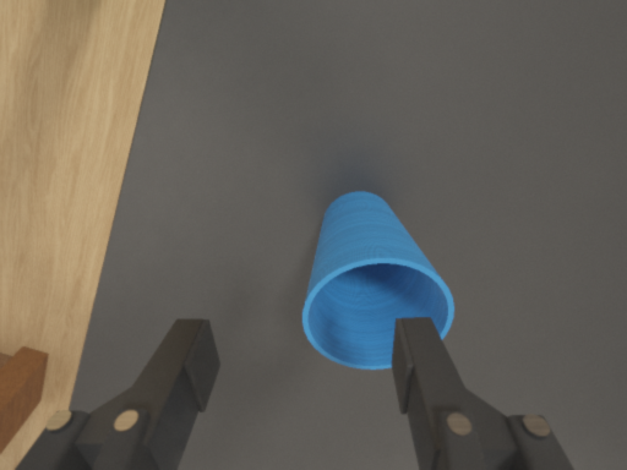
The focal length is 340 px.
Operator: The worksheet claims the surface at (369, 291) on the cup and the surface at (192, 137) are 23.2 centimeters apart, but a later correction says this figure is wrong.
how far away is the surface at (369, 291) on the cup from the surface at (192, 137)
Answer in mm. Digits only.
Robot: 169
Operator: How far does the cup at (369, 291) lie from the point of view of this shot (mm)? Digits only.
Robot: 250
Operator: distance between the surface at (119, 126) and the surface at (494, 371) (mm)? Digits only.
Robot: 922
